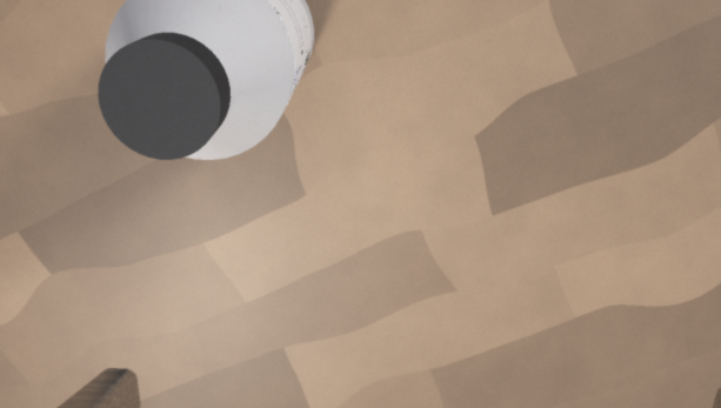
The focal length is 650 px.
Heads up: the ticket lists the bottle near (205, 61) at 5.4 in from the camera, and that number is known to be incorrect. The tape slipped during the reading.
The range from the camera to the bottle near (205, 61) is 6.3 in.
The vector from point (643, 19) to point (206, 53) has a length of 7.8 in.
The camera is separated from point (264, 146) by 11.8 in.
